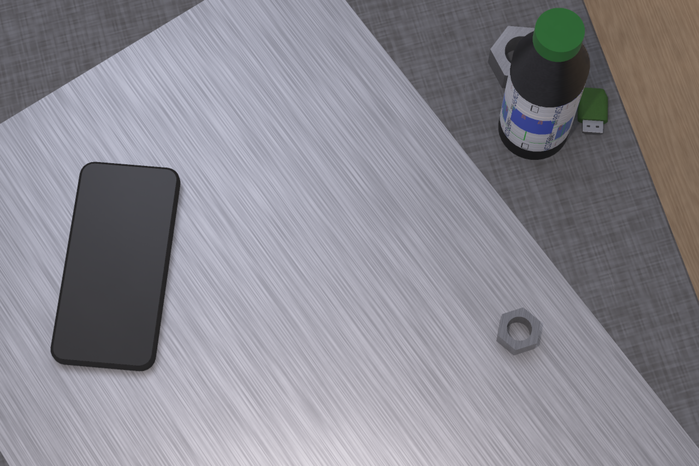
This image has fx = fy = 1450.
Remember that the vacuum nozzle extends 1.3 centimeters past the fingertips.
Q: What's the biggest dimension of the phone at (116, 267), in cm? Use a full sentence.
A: The overall length of the phone at (116, 267) works out to 14.2 centimeters.
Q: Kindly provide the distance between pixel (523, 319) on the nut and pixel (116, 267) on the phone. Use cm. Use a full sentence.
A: The direct distance between pixel (523, 319) on the nut and pixel (116, 267) on the phone works out to 27.2 centimeters.
